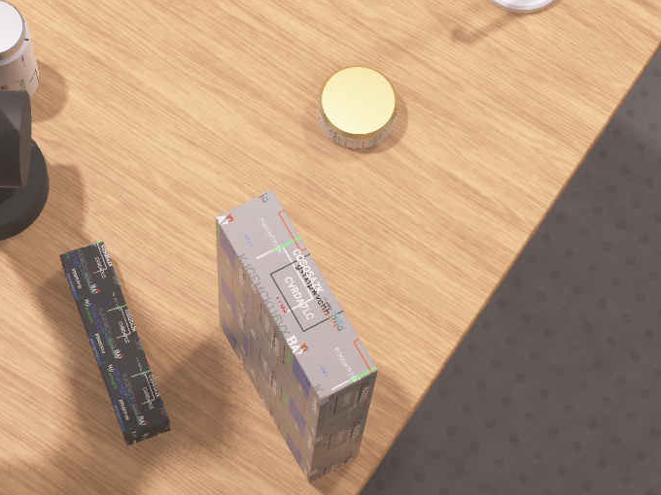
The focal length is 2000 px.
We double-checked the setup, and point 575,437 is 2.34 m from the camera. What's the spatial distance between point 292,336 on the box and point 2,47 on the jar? Roughly 0.39 m.
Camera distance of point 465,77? Roughly 1.71 m.
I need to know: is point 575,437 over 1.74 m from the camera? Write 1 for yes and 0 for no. 1
